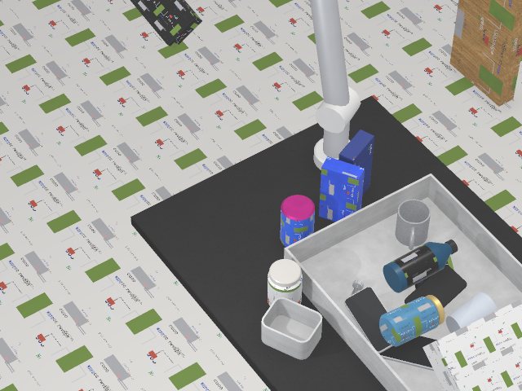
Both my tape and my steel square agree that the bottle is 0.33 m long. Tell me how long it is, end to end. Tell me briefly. 0.33 m.
